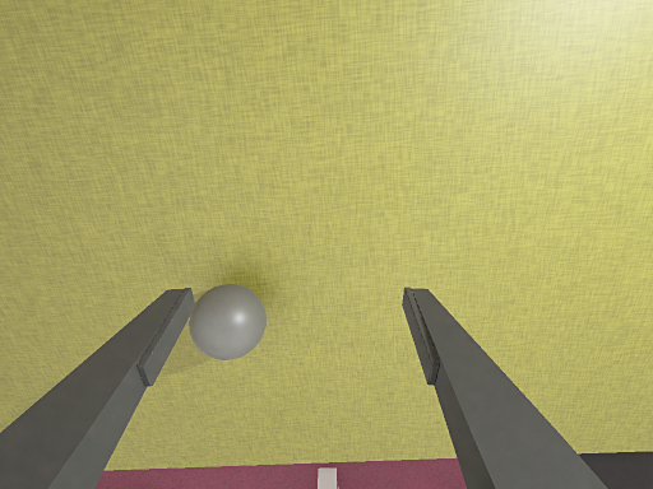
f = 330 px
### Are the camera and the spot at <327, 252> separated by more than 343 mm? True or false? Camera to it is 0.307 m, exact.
false

